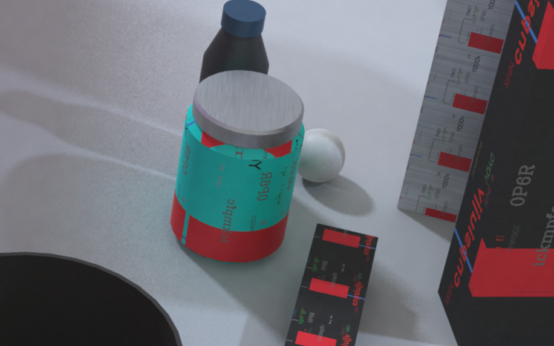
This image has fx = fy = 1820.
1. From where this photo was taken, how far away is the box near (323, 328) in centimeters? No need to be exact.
116
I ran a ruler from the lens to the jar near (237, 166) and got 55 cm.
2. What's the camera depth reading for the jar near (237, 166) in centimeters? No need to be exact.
55
